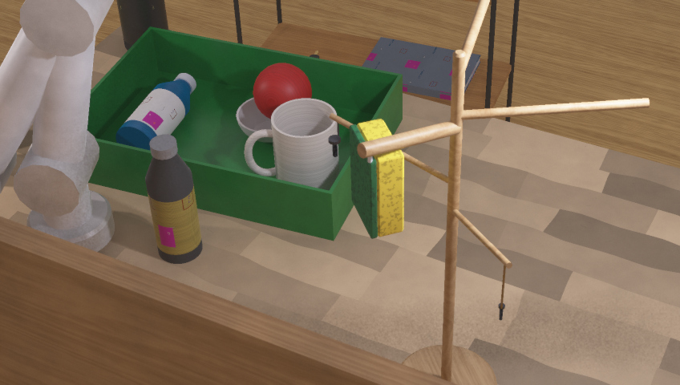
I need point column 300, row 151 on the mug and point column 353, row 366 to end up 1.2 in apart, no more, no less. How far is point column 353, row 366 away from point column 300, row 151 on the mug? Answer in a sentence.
The distance from point column 300, row 151 on the mug to point column 353, row 366 is 28.4 in.
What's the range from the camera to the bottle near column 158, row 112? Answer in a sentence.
In camera coordinates, the bottle near column 158, row 112 has a depth of 60 in.
